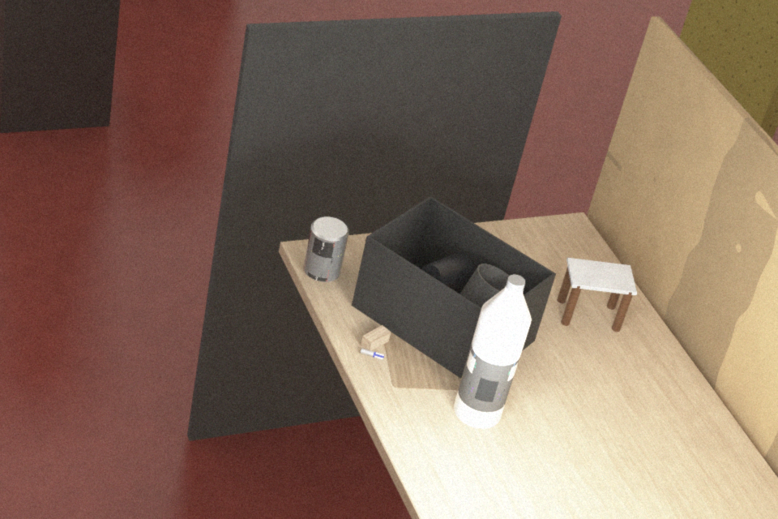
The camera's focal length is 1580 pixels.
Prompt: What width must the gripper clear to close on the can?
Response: Maybe 0.07m.

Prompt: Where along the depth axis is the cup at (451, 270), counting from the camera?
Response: Estimated at 2.95m.

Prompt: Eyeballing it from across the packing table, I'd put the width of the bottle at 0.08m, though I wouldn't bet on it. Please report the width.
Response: Approximately 0.09m.

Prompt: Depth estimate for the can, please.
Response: Estimated at 3.02m.

